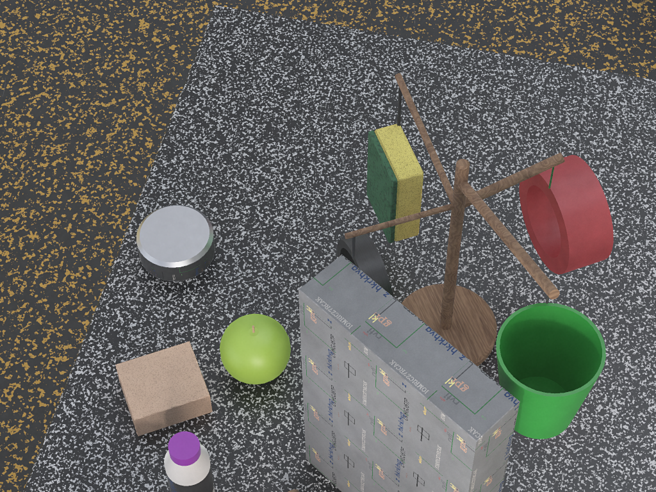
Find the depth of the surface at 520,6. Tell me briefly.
116.6 in.
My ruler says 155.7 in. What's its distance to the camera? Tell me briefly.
According to the information above, 155.7 in.
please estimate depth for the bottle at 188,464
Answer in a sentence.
The camera is 72.2 in from the bottle at 188,464.
